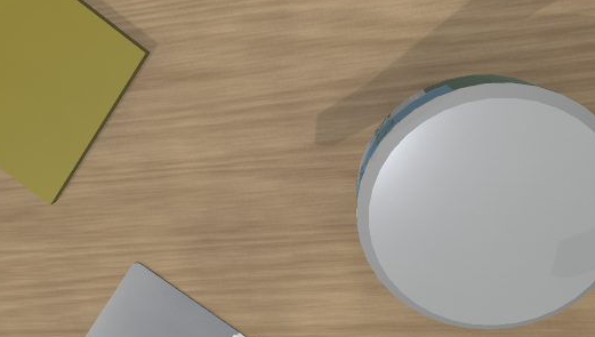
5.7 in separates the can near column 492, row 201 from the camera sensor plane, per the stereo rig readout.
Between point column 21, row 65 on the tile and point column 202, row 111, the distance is 2.4 in.
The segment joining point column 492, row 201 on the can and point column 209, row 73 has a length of 3.6 in.
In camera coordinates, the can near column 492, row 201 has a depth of 5.7 in.
